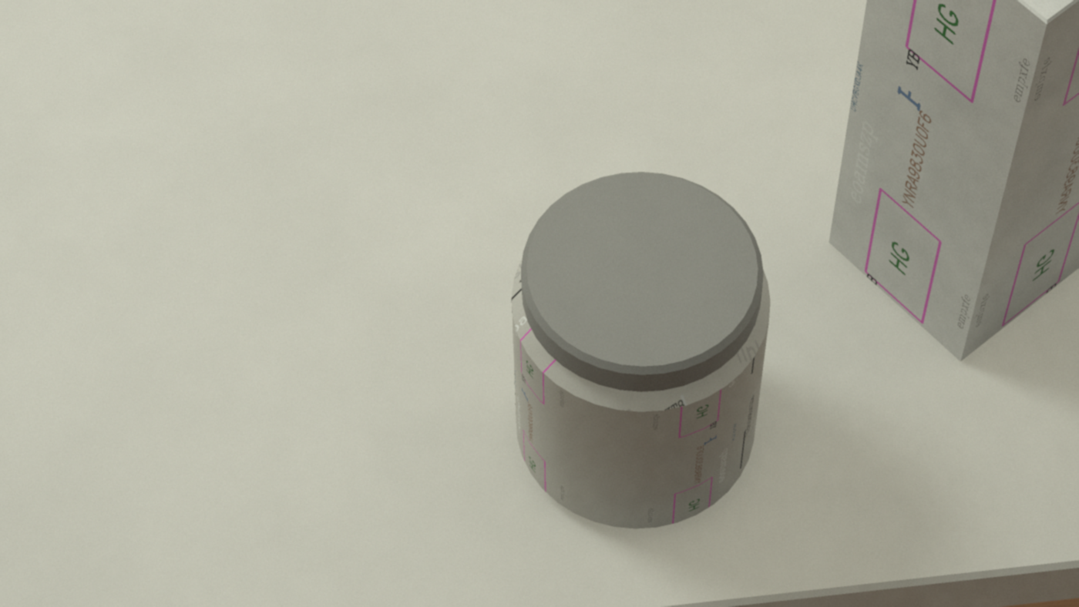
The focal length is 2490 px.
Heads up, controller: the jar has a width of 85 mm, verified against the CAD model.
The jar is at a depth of 810 mm.
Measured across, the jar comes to 85 mm.
